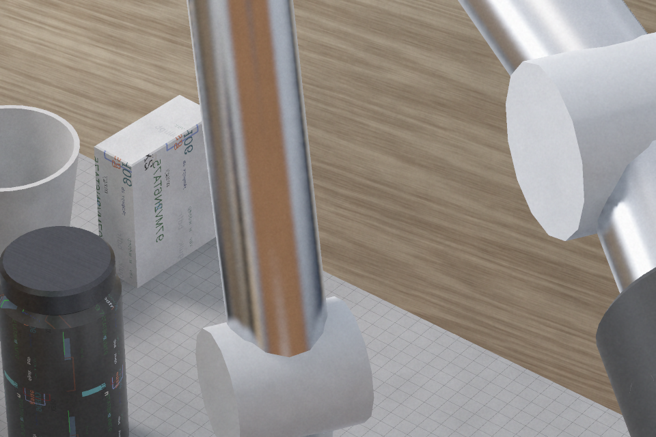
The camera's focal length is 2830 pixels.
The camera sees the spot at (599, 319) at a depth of 73 inches.
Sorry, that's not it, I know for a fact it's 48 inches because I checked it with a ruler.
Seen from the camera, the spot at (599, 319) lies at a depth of 48 inches.
